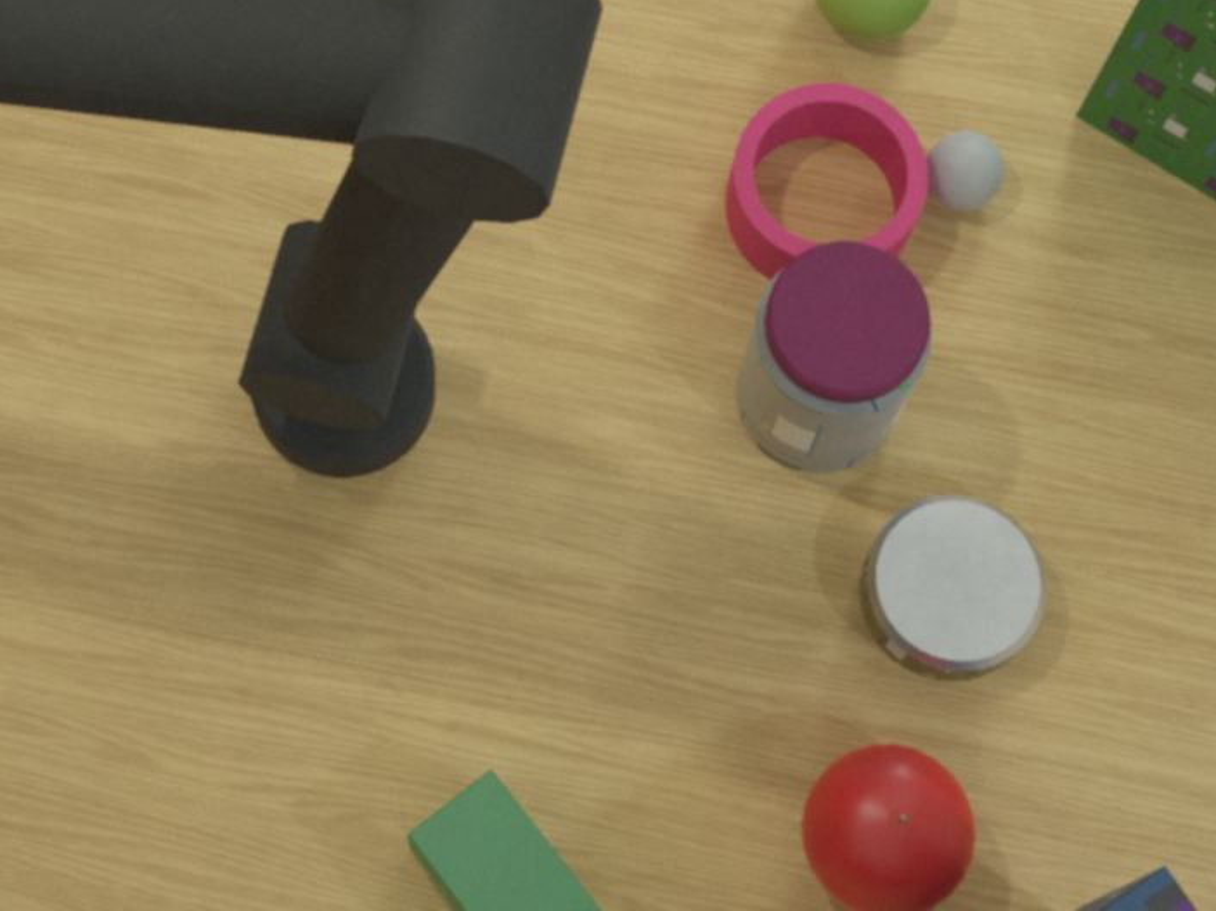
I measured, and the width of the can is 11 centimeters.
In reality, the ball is 4.9 centimeters wide.
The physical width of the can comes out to 11 centimeters.
